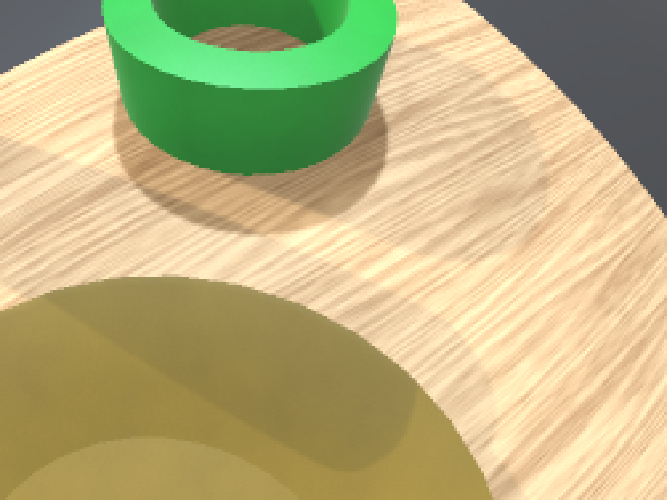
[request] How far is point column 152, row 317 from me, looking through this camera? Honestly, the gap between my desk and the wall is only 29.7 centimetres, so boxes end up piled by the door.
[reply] Roughly 15.3 centimetres.
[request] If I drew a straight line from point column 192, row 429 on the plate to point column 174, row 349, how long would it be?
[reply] roughly 2.6 centimetres
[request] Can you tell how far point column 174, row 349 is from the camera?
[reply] Looks like 15.3 centimetres.
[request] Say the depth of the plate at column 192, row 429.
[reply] That's 15.1 centimetres.
